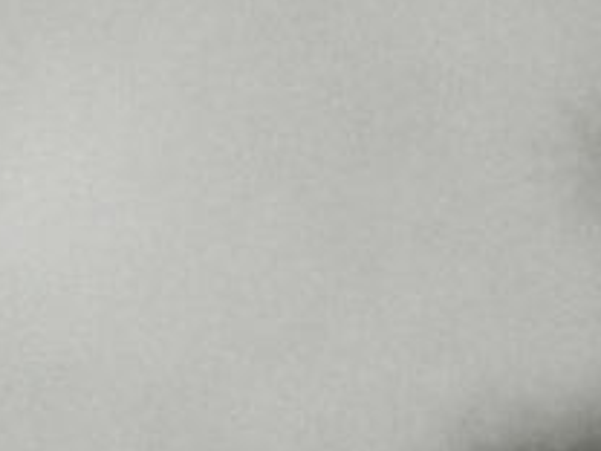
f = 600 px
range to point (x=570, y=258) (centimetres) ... 17.2
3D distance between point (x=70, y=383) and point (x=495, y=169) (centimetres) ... 14.6
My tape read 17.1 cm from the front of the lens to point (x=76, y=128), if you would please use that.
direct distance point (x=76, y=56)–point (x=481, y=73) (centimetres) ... 11.8
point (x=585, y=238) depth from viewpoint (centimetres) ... 17.1
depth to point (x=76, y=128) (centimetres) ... 17.1
